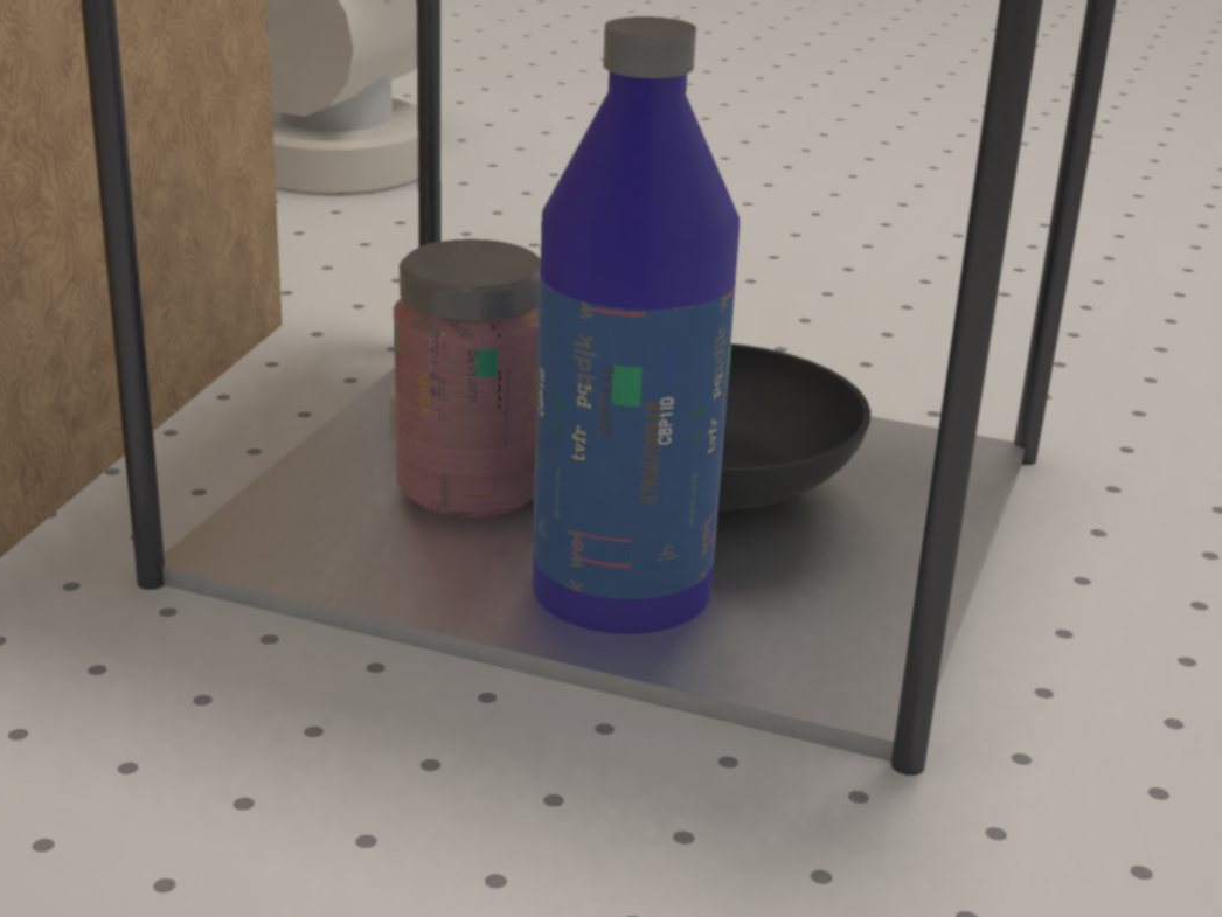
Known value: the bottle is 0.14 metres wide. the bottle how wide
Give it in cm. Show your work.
Actual size ≈ 14.0 cm (given)
There's nothing to calculate: the width is 14.0 cm.
